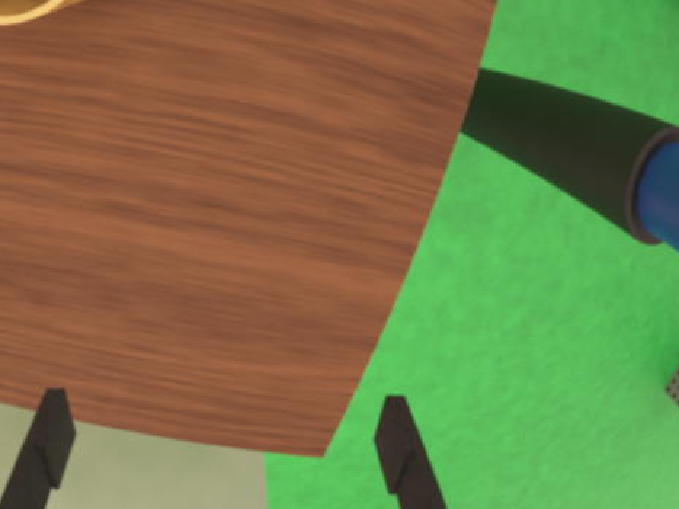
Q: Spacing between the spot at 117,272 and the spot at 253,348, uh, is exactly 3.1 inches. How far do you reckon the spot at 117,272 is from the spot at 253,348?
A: 3.1 inches
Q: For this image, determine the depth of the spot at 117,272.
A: 8.3 inches
